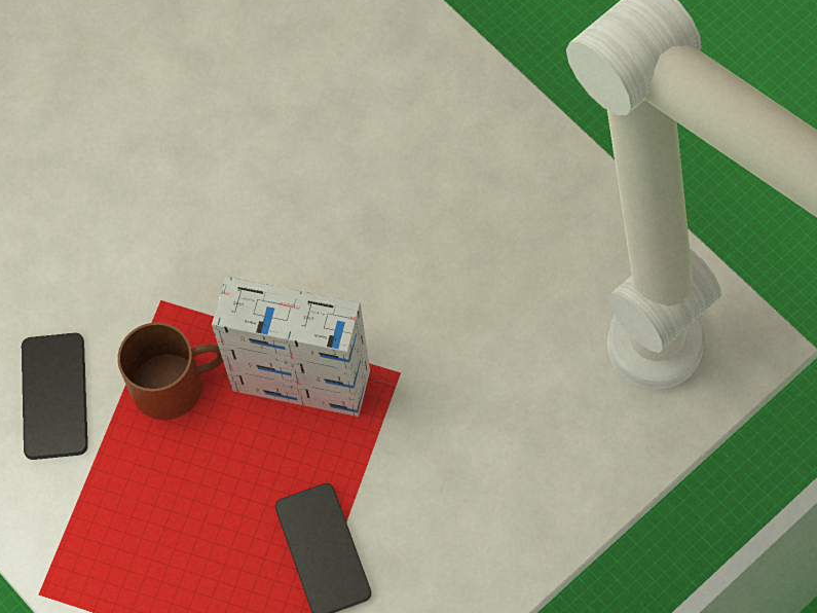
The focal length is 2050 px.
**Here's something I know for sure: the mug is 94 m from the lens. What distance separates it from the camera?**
It looks closer to 2.5 m, so I'd double-check that 94 m.

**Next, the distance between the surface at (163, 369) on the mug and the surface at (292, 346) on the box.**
Roughly 0.26 m

